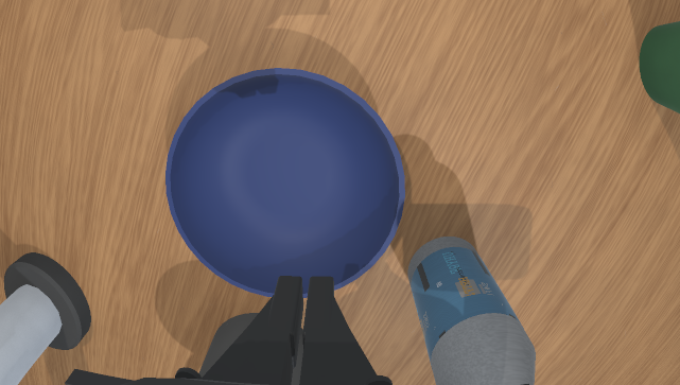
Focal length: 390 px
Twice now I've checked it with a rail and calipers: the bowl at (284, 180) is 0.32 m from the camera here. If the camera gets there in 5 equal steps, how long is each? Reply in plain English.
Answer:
That comes to 0.064 m.
